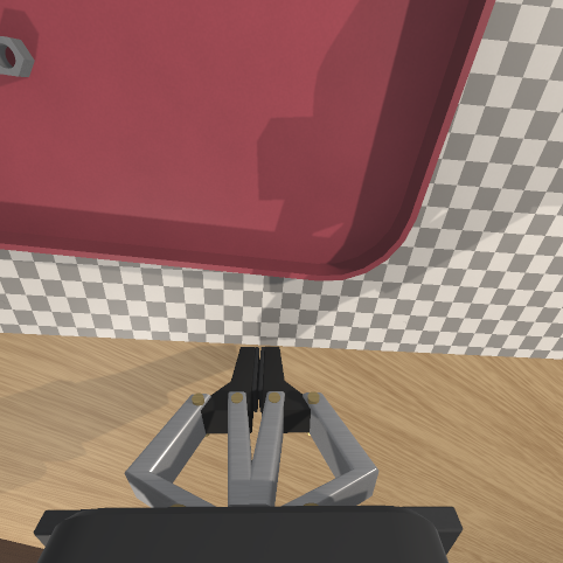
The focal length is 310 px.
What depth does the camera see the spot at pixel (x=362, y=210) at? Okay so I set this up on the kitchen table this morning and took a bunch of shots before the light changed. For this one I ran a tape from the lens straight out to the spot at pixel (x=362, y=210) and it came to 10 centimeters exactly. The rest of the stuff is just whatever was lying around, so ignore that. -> 10 centimeters
